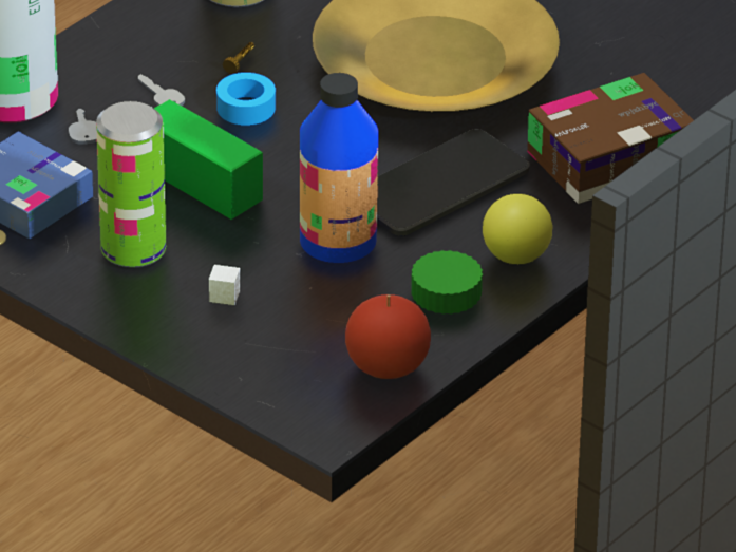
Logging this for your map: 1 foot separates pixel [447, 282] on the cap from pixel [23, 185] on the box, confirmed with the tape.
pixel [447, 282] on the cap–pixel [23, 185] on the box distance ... 1 foot
